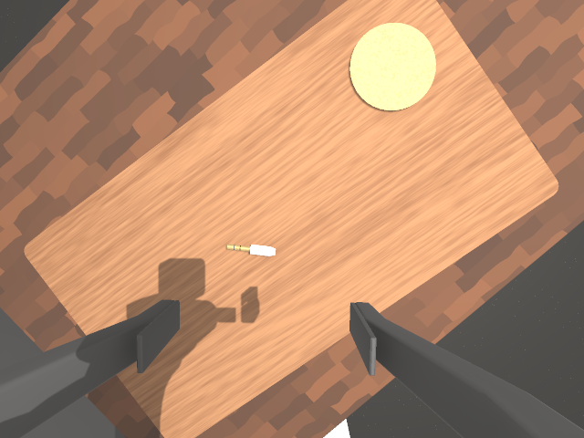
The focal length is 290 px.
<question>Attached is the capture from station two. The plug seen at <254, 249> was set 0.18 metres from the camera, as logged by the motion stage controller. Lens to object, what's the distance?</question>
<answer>0.18 metres</answer>
